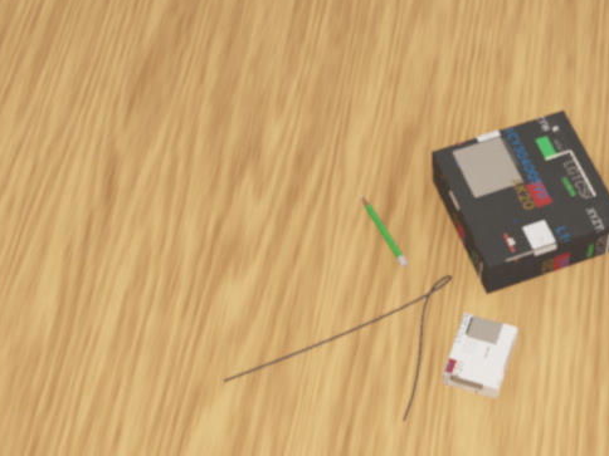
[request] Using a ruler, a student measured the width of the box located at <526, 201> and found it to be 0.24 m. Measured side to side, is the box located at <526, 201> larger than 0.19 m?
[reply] Yes.
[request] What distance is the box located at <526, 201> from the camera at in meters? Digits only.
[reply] 2.32
